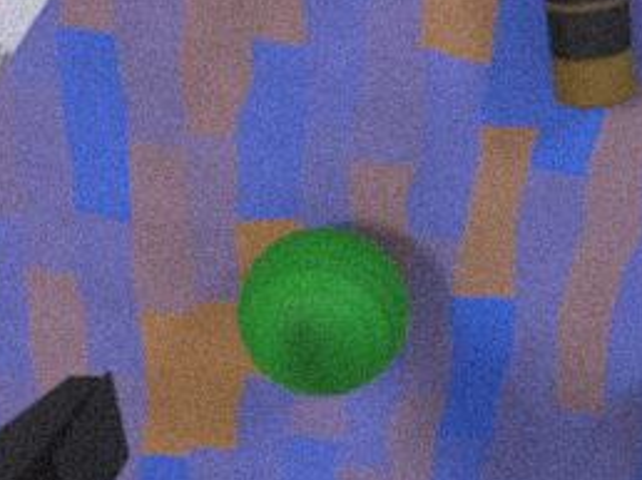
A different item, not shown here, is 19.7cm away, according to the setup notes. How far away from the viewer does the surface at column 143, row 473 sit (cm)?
Somewhere near 29.4cm.

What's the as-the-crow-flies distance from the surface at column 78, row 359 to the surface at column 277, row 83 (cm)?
About 9.7cm.

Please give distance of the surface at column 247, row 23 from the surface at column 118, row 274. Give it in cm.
About 7.6cm apart.

